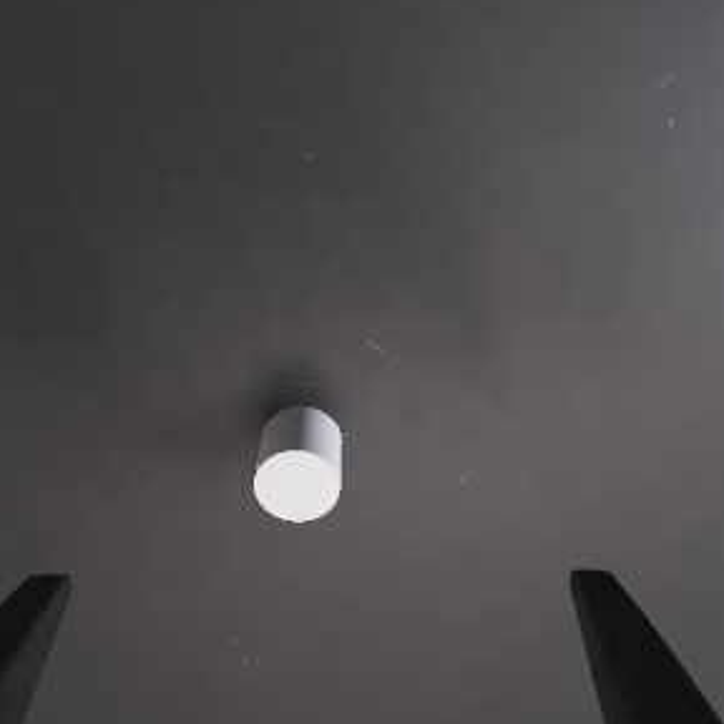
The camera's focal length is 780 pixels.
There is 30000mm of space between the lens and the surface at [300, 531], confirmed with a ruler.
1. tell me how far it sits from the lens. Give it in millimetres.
About 205mm, going by the photo. Is 30000mm a typo?
